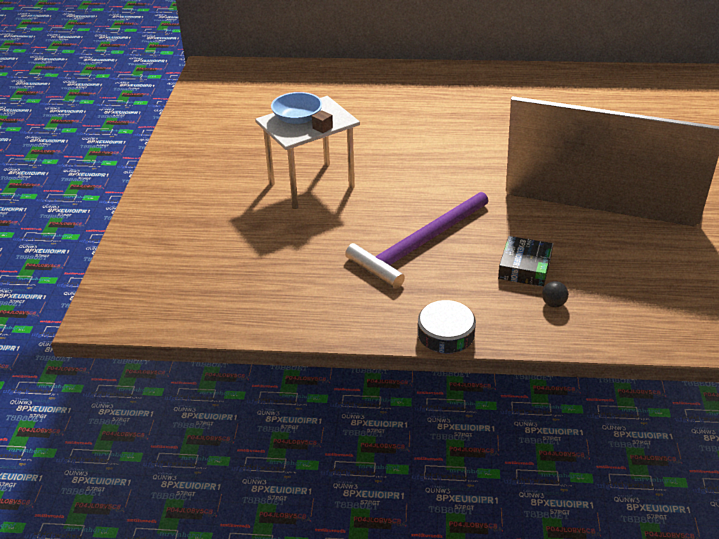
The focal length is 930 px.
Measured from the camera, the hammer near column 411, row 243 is 1.5 meters away.
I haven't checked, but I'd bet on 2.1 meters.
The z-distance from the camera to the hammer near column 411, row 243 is 1.5 meters.
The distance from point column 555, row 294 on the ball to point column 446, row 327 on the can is 0.2 meters.
